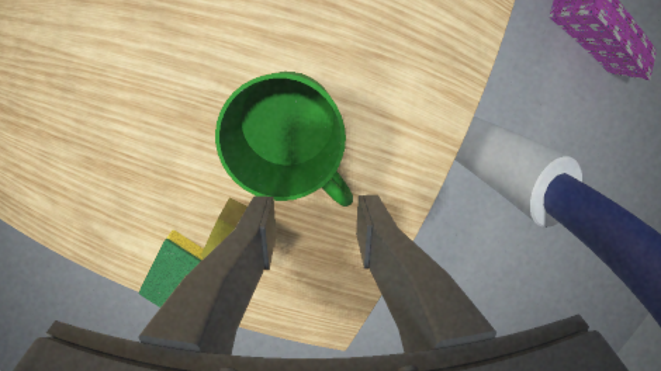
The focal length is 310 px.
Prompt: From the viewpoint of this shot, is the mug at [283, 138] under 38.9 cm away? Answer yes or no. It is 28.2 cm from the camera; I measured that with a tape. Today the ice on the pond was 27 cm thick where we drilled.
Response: Yes

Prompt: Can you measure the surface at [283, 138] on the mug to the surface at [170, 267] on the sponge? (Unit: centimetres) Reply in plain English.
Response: I get 18.8 cm.

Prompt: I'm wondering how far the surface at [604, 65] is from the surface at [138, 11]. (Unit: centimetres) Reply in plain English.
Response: 190.4 cm

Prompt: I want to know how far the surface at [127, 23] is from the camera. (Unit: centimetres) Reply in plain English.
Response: It's 23 cm away.

